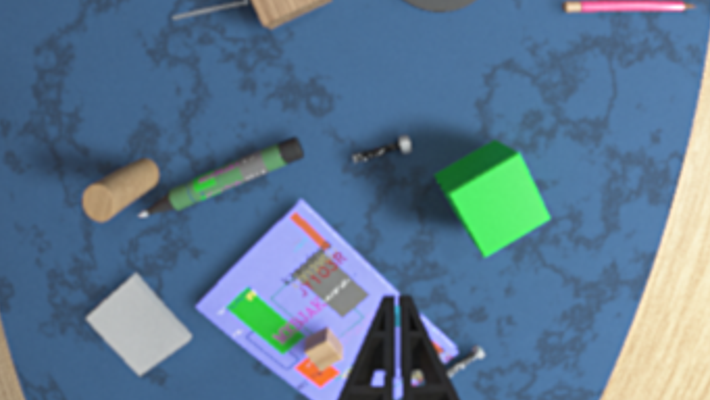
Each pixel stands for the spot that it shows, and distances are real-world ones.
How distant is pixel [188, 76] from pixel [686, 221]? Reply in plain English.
As the crow flies, pixel [686, 221] to pixel [188, 76] is 138 cm.
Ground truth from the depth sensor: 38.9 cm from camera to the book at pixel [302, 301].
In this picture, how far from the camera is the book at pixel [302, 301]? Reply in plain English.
Along the camera's viewing axis, the book at pixel [302, 301] is 38.9 cm out.
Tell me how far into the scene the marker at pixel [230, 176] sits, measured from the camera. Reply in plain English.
The z-distance from the camera to the marker at pixel [230, 176] is 34.9 cm.
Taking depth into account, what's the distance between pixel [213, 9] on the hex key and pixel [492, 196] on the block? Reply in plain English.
The direct distance between pixel [213, 9] on the hex key and pixel [492, 196] on the block works out to 25 cm.
